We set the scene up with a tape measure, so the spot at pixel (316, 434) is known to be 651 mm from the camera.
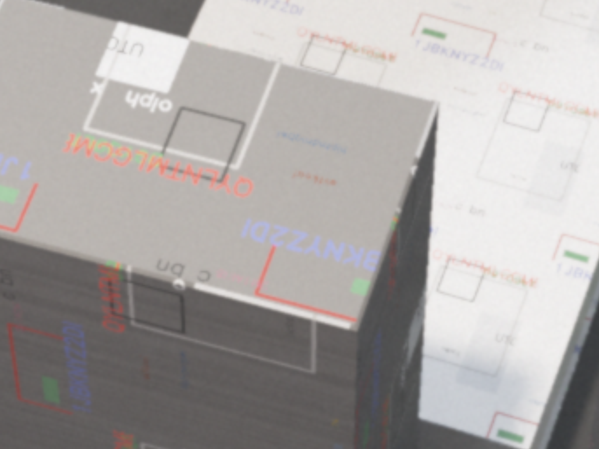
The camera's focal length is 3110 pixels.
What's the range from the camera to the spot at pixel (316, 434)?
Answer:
651 mm.
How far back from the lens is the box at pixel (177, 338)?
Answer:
About 637 mm.
